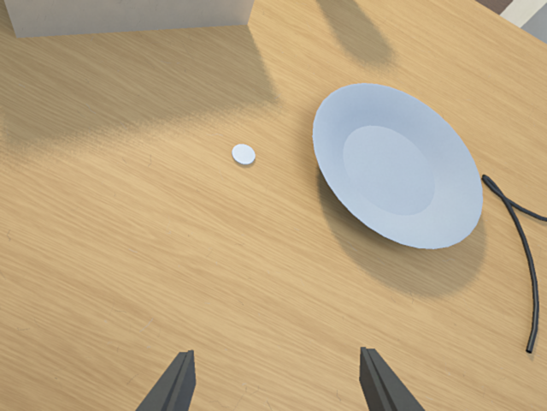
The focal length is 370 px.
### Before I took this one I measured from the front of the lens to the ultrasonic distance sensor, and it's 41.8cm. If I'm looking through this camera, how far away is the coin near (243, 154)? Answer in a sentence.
The camera is 30.5cm from the coin near (243, 154).

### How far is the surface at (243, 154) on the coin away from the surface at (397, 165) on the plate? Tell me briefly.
Estimated: 15.4cm.

